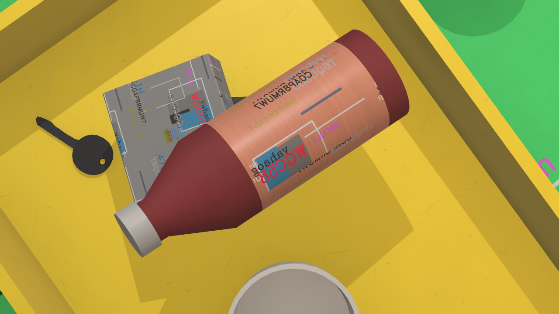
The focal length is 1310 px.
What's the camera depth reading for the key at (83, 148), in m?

The depth is 0.886 metres.

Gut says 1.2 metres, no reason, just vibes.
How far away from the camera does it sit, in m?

0.886 metres from the camera.

